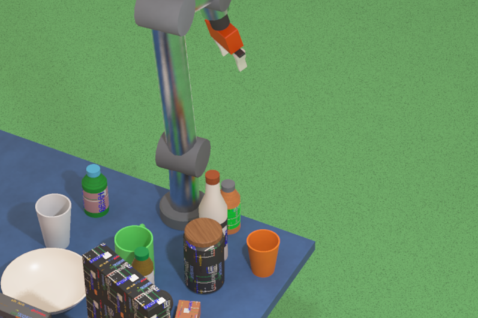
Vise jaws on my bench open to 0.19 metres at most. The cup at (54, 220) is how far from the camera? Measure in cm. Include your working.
Actual span ≈ 11.5 cm
Edges: (53, 194), (53, 247)
Span in the image = 247 − 194 = 53 px
Focal length ≈ 1550 px
Distance = focal length × actual span / span in the image = 1550 × 11.5 / 53 = 336.3 cm
